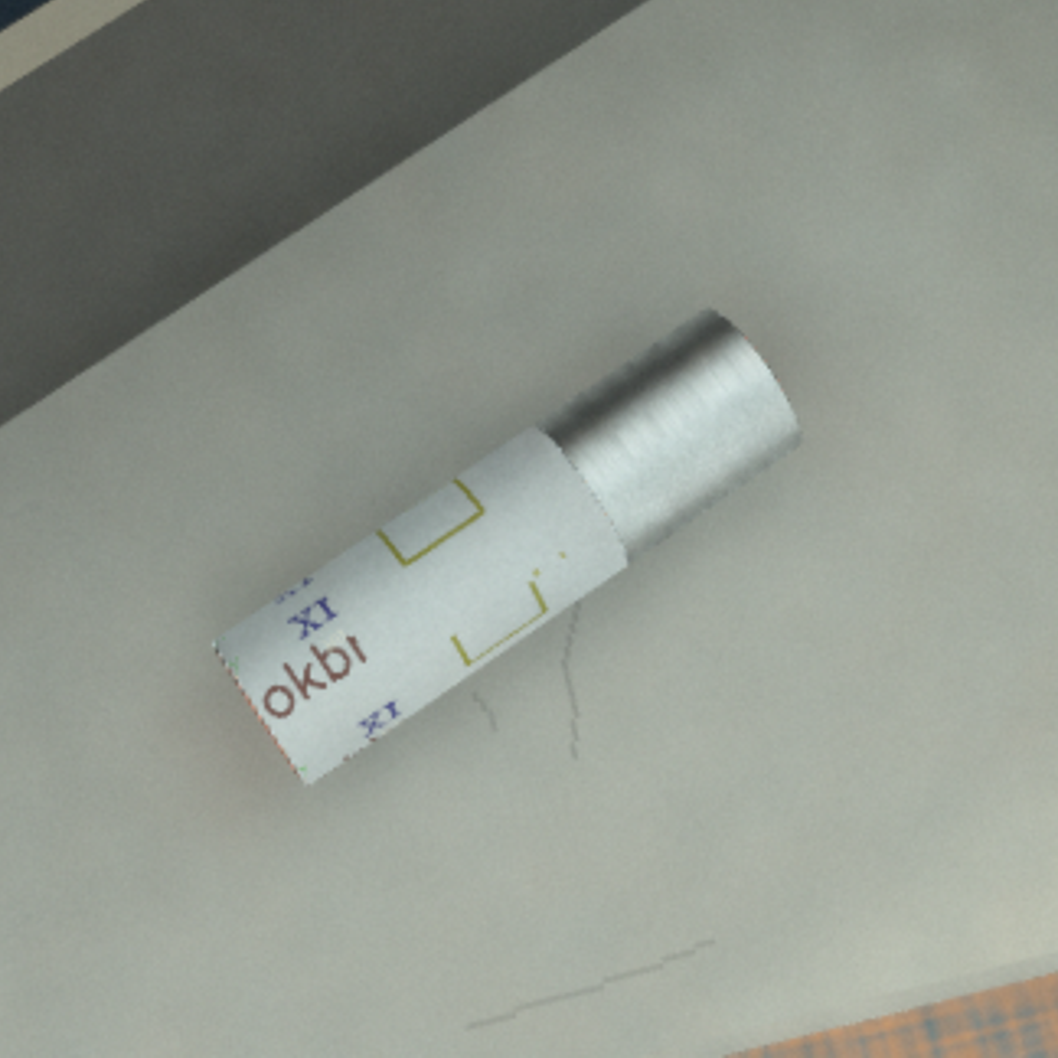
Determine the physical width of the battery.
1.8 centimetres.
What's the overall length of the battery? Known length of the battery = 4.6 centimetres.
4.6 centimetres.
